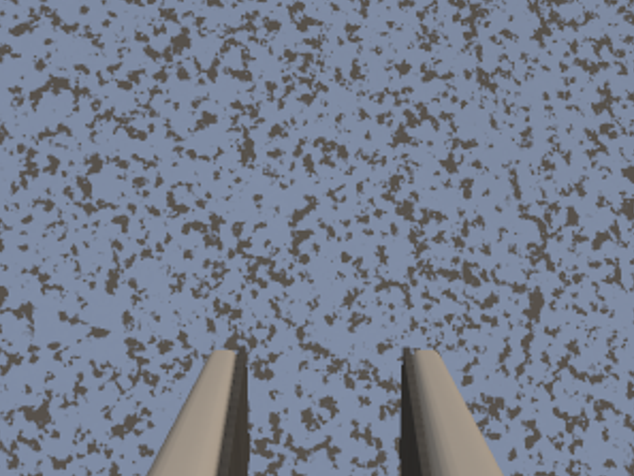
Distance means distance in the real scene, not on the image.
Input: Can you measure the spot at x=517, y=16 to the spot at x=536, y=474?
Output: 7.8 centimeters.
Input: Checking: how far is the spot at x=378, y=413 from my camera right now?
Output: 16 centimeters.
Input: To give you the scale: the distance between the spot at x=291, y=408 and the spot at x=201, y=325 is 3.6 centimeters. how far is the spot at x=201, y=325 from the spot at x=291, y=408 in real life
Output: 3.6 centimeters.
